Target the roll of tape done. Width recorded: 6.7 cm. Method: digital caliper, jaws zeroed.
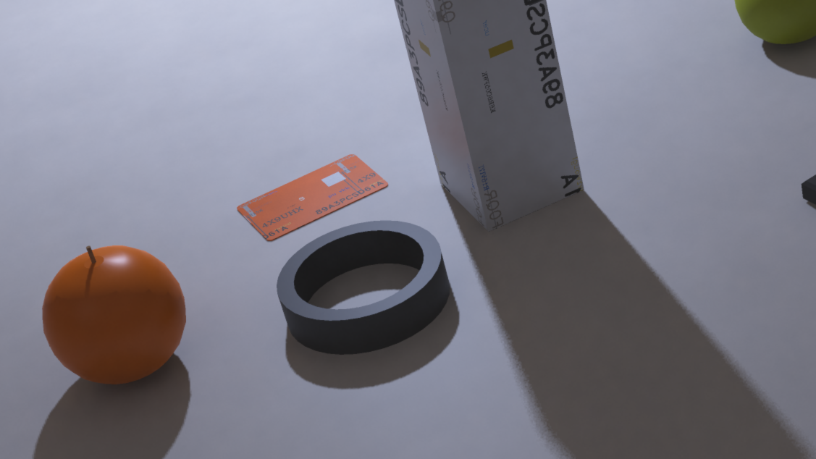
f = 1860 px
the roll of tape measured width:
6.7 cm
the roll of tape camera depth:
73.1 cm
